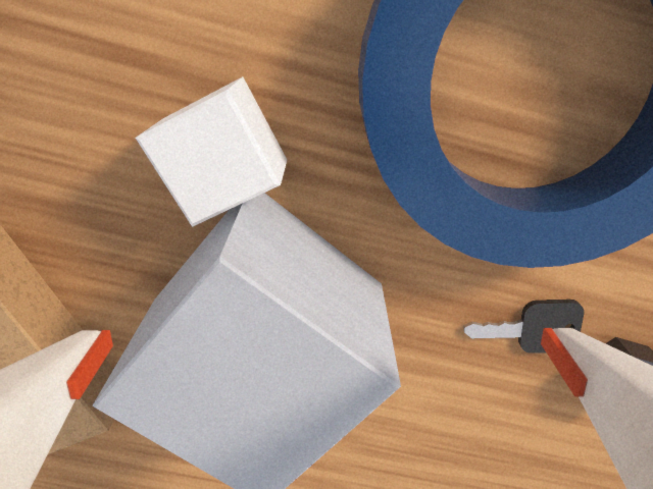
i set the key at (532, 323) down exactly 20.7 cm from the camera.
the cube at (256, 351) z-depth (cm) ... 14.2
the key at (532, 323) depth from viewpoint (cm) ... 20.7
